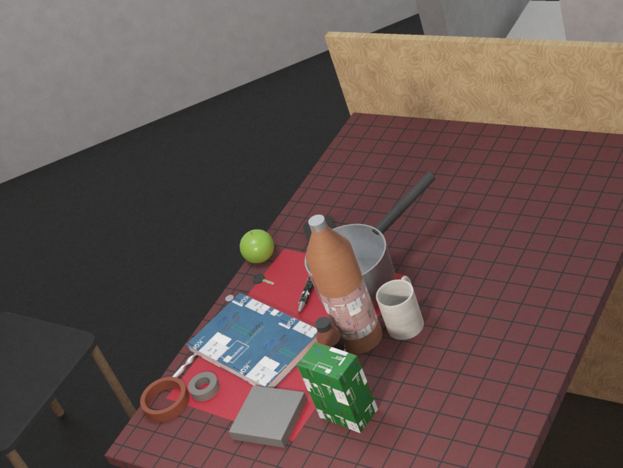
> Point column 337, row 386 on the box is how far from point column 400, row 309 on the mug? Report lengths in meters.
~0.24 meters
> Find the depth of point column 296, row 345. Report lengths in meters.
Its depth is about 2.26 meters.
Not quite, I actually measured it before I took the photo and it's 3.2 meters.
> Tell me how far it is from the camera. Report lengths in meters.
It's 3.2 meters away.
